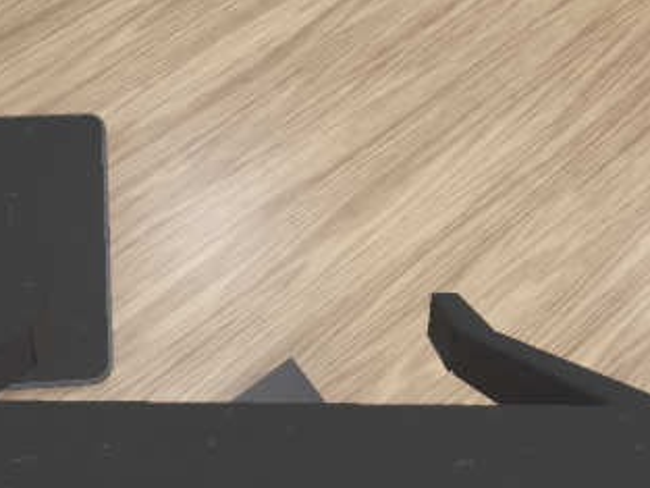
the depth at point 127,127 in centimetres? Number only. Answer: 39
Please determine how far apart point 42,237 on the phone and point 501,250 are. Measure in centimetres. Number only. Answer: 25.5
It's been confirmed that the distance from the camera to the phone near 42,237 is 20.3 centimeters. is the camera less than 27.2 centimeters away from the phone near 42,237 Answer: Yes.
